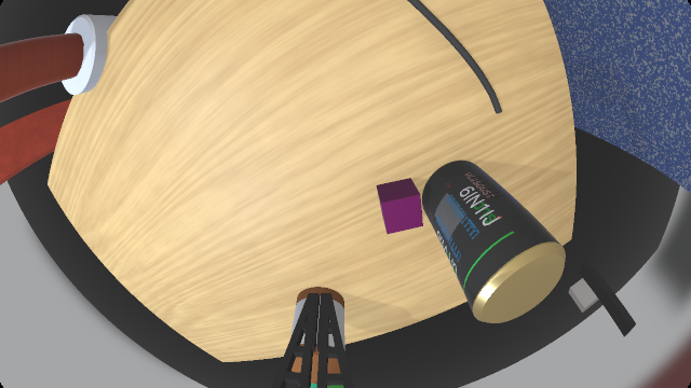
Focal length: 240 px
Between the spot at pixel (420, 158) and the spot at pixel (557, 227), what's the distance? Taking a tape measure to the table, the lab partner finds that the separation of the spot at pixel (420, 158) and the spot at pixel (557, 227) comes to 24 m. That 24 m doesn't fit this picture. I'd estimate 23.7 cm.
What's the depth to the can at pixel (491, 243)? Estimated at 11.1 cm.
